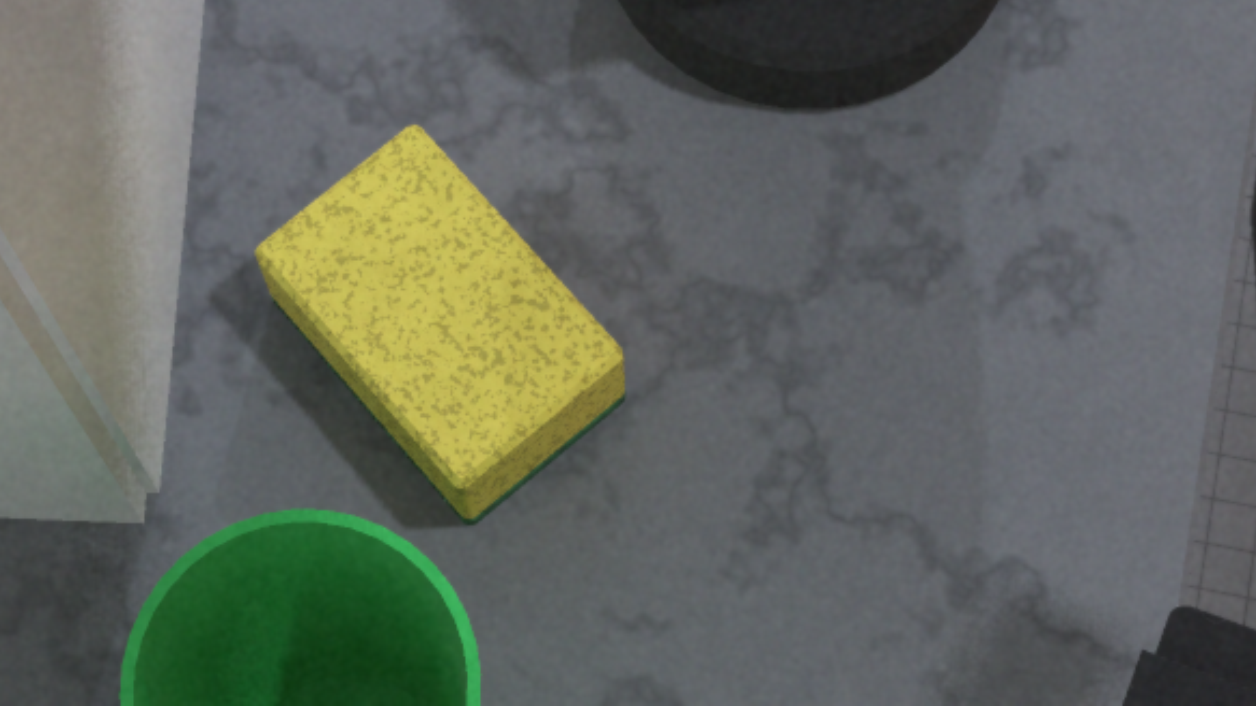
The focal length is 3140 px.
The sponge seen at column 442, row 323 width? Around 0.059 metres
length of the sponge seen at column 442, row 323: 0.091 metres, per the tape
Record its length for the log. 0.091 metres
